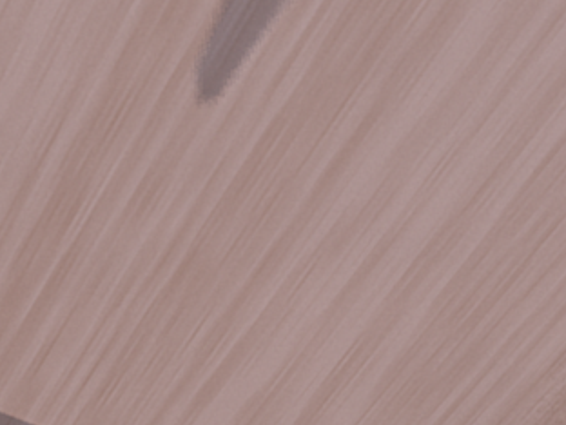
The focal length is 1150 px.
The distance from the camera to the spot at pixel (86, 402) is 212 millimeters.
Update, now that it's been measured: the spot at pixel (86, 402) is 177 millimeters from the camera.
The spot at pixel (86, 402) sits 177 millimeters from the camera.
